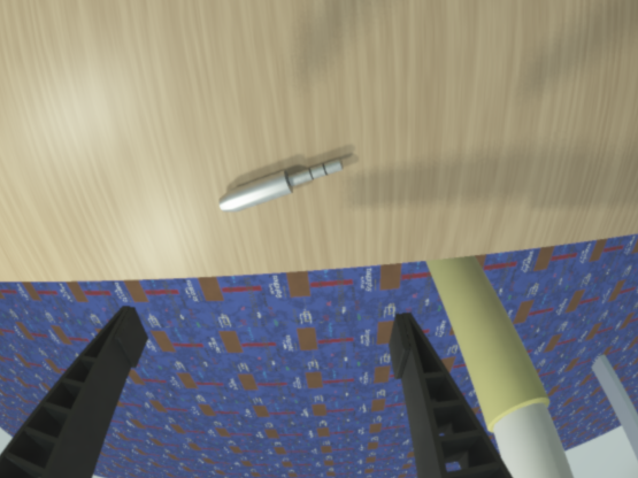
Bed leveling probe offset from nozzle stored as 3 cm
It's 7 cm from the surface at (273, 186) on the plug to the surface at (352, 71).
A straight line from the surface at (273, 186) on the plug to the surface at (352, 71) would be 7 cm long.
